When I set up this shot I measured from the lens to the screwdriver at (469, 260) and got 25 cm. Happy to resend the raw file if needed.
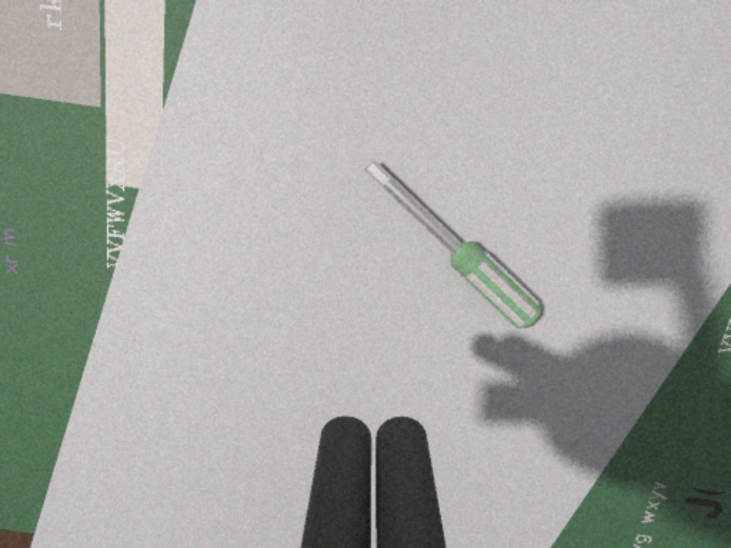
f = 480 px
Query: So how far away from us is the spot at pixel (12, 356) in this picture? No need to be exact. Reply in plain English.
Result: The distance between the lens and the spot at pixel (12, 356) is 30 cm.
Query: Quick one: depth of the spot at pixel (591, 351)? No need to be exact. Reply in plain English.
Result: Measured from the camera, the spot at pixel (591, 351) is 28 cm away.
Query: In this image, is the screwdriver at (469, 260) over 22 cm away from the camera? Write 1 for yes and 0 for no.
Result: 1
